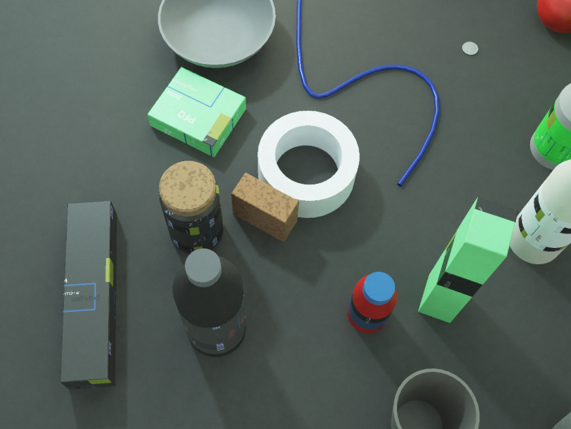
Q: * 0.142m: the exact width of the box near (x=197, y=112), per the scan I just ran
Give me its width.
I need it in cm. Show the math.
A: True span ~ 14.2 cm, as given
No estimate is needed, so the answer is 14.2 cm.
